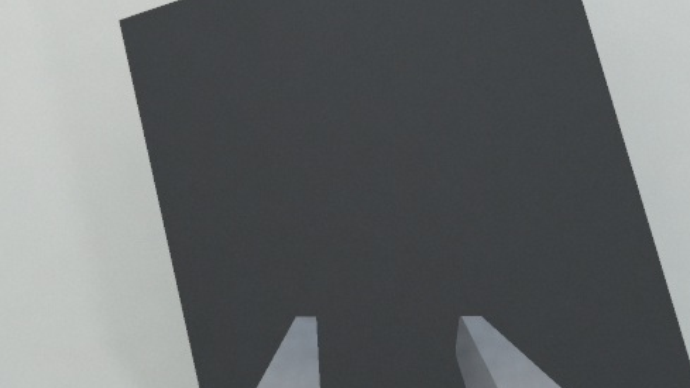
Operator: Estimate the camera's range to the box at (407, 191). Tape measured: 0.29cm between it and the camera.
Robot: 0.29cm can't be right. It looks like about 18.9cm.
